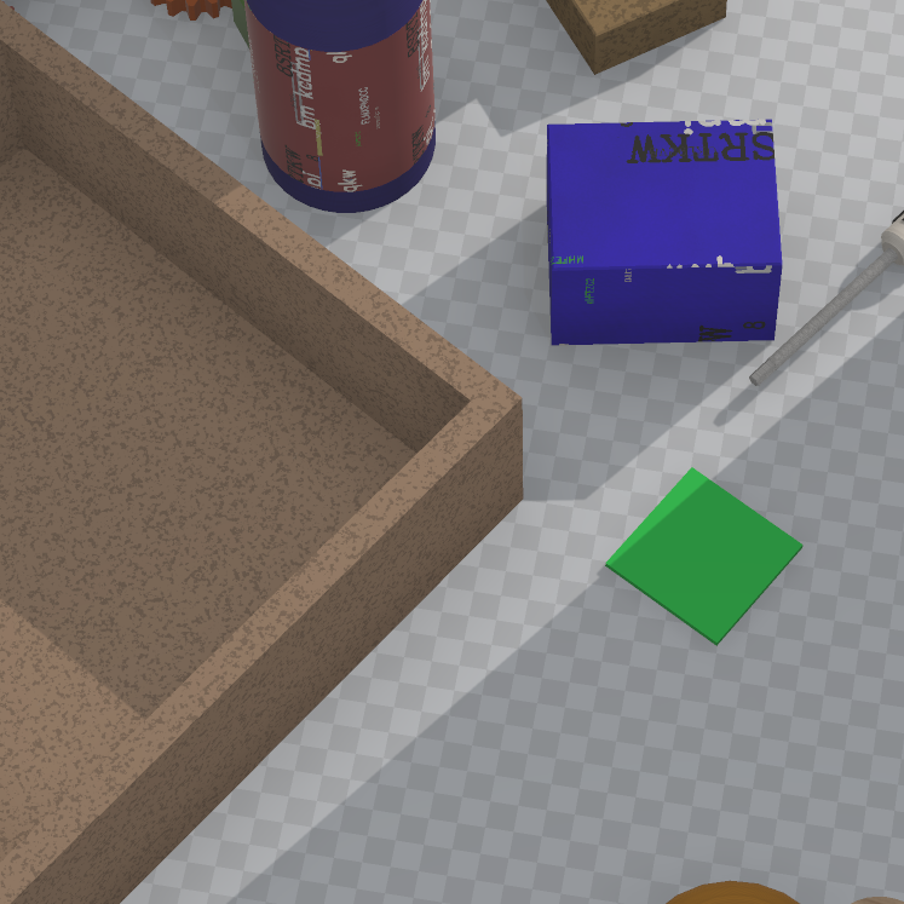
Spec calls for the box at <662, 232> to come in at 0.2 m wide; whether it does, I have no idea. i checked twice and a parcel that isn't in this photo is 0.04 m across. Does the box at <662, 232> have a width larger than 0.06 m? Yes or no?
yes
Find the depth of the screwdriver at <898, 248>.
1.39 m
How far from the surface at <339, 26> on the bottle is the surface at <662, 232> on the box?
0.14 m
